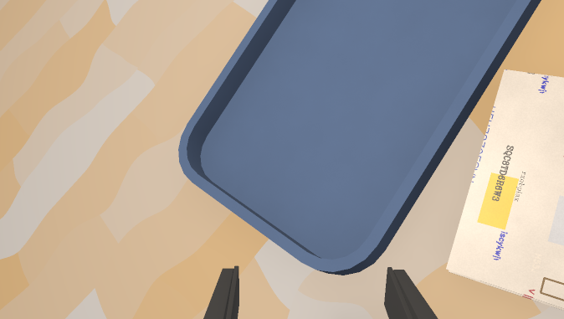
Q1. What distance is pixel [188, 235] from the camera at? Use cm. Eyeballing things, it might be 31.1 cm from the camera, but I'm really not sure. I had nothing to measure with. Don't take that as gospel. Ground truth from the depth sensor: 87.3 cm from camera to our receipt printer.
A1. 37.2 cm.

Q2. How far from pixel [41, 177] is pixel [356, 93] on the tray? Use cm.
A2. 30.6 cm.

